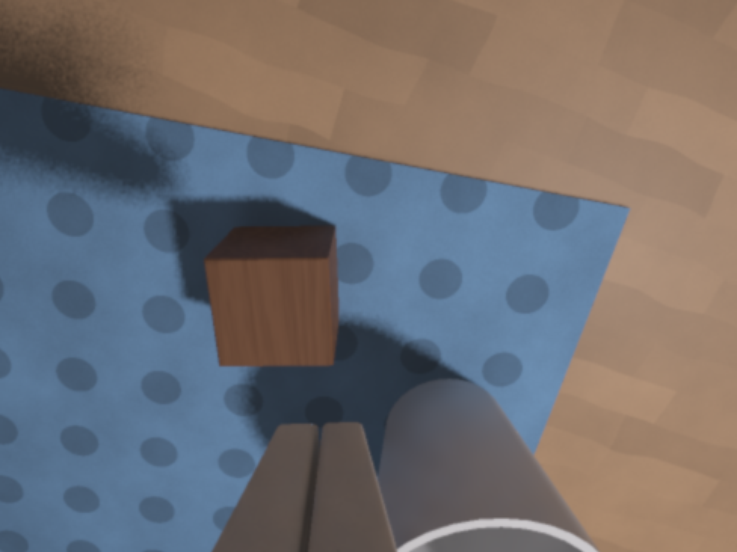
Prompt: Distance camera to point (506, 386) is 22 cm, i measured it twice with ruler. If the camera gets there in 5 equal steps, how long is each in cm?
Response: 4.4 cm.

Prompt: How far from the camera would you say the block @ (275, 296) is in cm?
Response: 15.9 cm.

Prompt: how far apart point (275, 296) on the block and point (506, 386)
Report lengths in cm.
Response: 12 cm.

